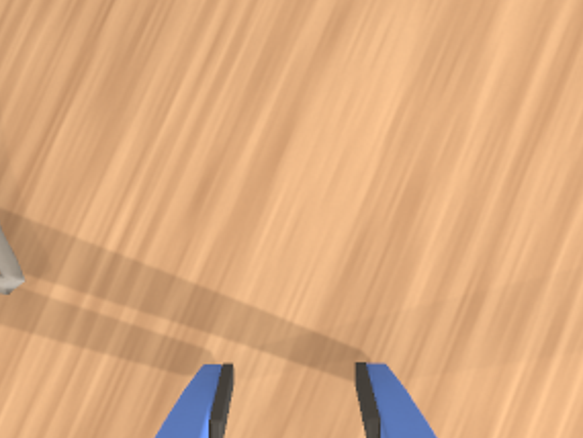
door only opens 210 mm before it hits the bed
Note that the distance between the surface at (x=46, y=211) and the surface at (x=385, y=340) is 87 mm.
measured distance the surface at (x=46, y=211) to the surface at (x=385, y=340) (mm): 87
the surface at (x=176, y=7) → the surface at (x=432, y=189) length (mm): 77
